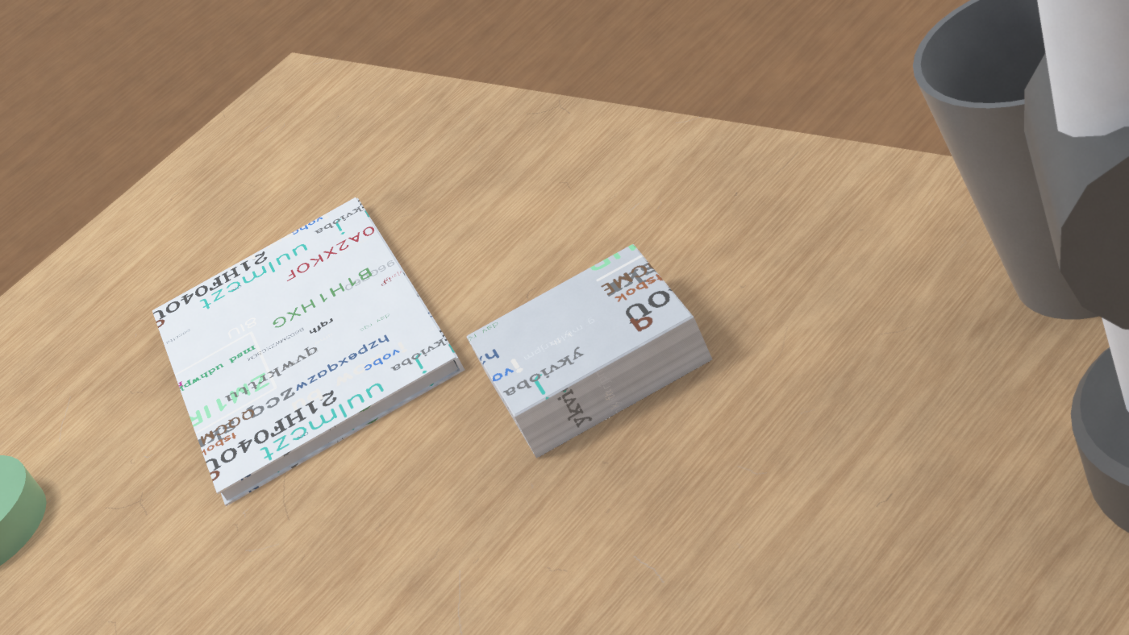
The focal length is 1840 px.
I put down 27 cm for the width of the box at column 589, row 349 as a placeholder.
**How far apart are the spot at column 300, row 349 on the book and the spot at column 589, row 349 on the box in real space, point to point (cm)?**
18.4

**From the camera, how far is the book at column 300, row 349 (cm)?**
90.6

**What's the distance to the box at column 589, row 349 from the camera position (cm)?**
78.7

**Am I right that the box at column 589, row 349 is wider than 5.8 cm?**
yes

